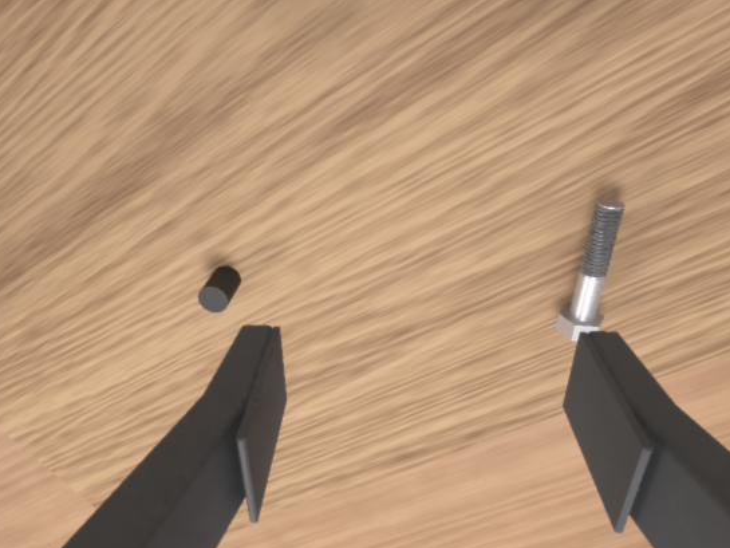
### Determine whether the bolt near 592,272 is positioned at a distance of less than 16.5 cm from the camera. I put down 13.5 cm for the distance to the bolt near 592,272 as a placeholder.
no

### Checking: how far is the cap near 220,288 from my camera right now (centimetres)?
25.4 cm

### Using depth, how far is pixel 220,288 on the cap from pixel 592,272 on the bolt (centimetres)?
17.2 cm

